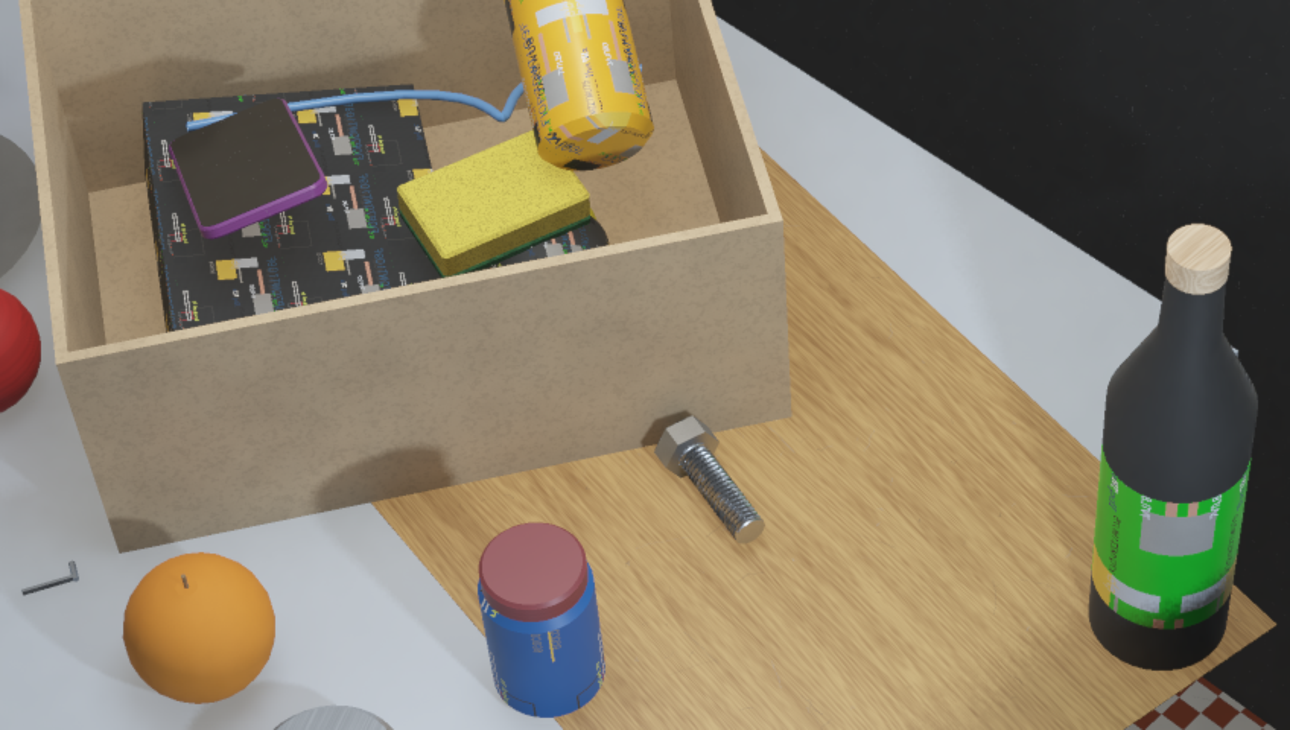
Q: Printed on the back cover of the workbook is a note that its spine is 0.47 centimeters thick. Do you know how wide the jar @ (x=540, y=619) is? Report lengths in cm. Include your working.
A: Depth ≈ 157.2 cm
Endpoints: (484, 630), (596, 609)
Size in pixels = √((596 - 484)² + (630 - 609)²) = 114 px
Focal length ≈ 2970 px
Real size = depth · size in pixels / focal length = 157.2 · 114 / 2970 = 6.0 cm
